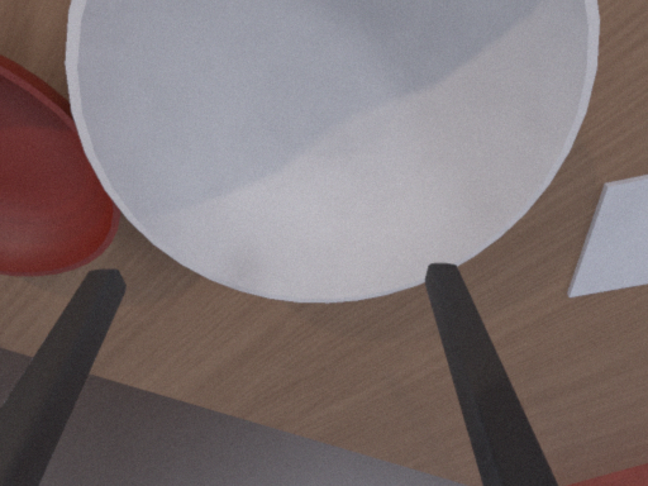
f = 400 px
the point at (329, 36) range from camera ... 15.9 cm
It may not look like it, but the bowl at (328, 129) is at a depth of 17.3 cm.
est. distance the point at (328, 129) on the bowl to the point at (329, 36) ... 3.8 cm
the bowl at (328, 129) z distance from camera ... 17.3 cm
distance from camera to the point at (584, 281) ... 26 cm
